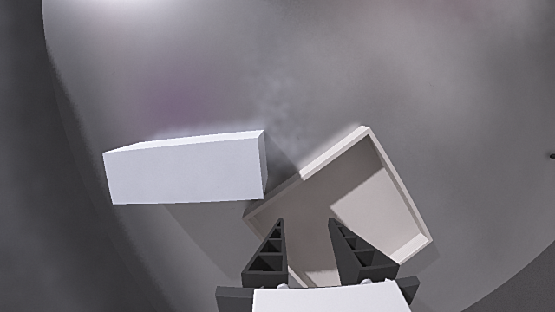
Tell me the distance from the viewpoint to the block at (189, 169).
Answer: Approximately 15.6 cm.
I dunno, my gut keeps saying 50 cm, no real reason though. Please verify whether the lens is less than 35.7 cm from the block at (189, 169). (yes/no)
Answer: Yes.
